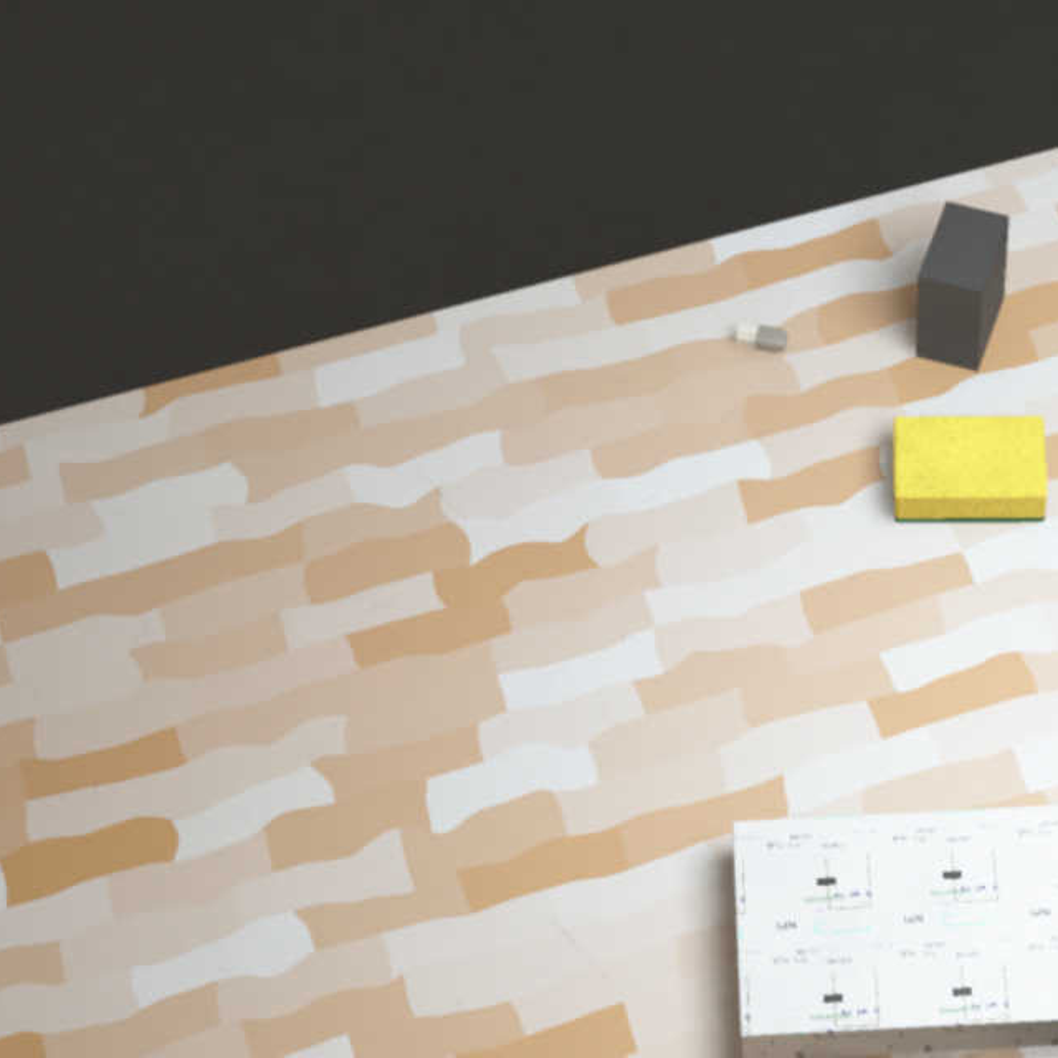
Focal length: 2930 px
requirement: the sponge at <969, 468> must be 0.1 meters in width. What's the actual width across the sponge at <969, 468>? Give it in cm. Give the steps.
Depth ≈ 207.1 cm
Edges: (969, 417), (971, 521)
Apparent size = √((971 - 969)² + (521 - 417)²) = 104 px
True size = depth · apparent size / focal length = 207.1 · 104 / 2930 = 7.4 cm
